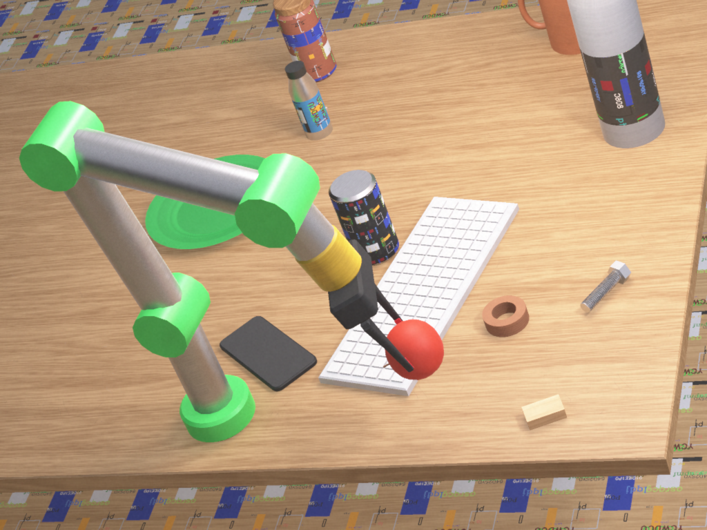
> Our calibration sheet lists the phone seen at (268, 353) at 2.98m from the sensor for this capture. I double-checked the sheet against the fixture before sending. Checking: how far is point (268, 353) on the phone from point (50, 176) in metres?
around 0.58m
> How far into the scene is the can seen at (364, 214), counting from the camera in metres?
around 3.01m
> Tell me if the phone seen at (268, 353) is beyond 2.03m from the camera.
yes
